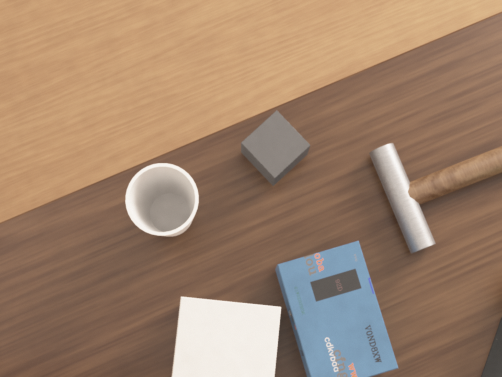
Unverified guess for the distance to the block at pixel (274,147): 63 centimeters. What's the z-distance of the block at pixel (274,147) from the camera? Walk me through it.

Real size ≈ 5.7 cm
Opposite edges: (254, 166), (294, 129)
Size in the image = √((294 − 254)² + (166 − 129)²) = 54 px
Focal length ≈ 950 px
Distance = focal length × real size ÷ size in the image = 950 × 5.7 ÷ 54 = 100.3 cm
